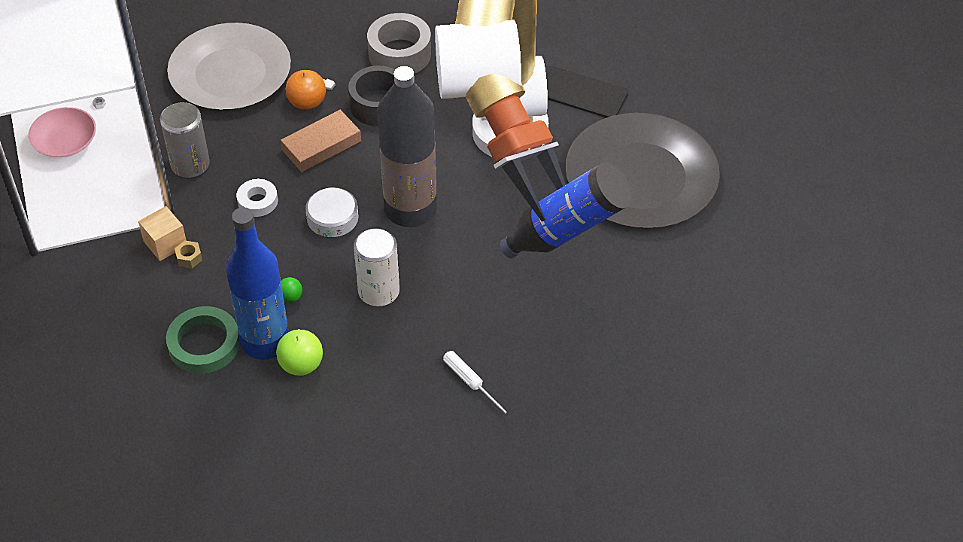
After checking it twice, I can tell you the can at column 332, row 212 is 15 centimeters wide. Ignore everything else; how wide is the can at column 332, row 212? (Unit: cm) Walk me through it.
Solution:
Physical span: about 15.0 cm (as stated)
Answer: 15.0 cm
